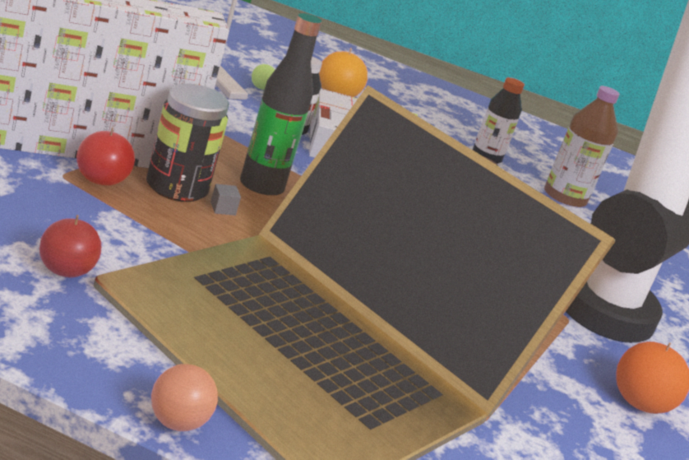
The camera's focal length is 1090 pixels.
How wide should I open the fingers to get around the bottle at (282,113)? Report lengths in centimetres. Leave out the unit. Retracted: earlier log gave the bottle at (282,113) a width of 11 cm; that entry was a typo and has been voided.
5.7

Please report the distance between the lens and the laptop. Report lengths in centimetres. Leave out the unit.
117.7

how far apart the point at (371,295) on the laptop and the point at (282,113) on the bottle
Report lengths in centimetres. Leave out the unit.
27.8

